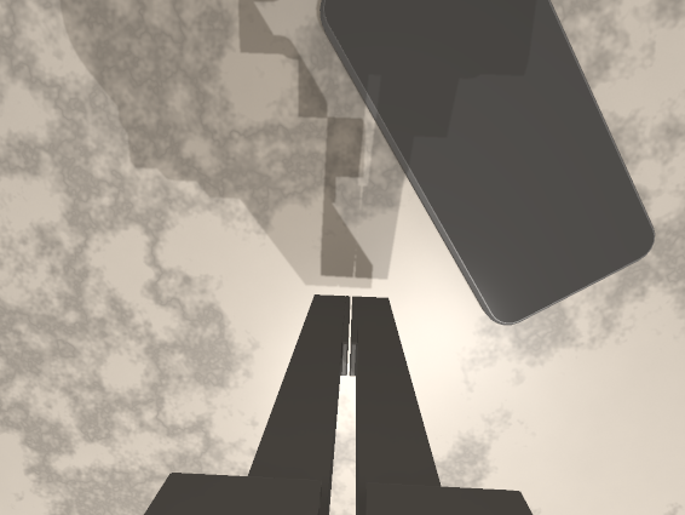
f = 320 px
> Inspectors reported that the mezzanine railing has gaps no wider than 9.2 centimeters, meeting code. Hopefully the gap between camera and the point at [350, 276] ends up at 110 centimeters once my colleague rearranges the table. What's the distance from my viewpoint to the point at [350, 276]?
About 15 centimeters
